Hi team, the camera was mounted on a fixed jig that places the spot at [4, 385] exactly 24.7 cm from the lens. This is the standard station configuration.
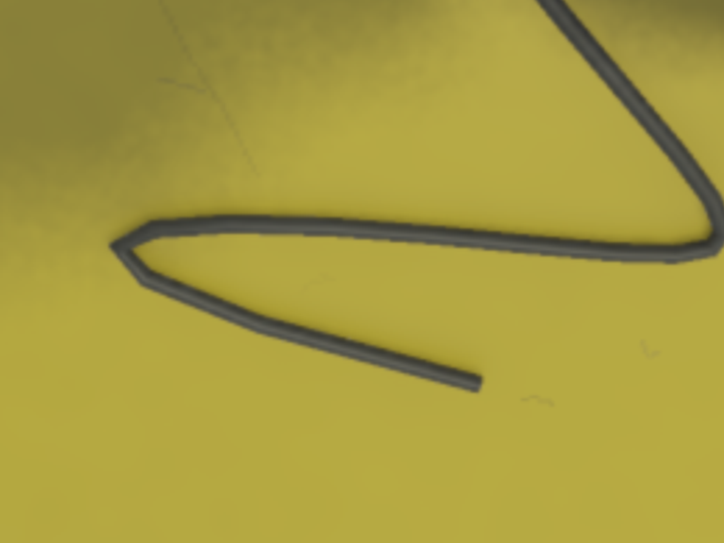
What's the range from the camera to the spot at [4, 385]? 24.7 cm
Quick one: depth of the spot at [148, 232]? 22.5 cm
